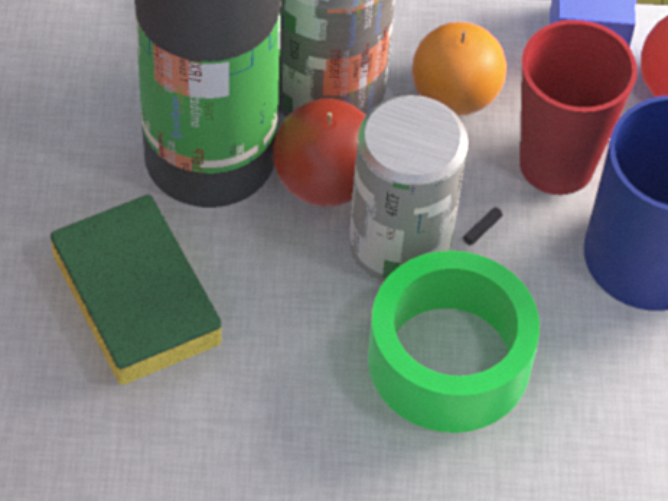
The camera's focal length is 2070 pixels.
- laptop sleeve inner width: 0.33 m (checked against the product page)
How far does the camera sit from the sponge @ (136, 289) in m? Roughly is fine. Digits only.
1.3
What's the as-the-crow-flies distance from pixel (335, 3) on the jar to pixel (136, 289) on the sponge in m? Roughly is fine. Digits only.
0.2
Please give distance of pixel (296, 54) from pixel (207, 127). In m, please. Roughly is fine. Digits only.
0.1
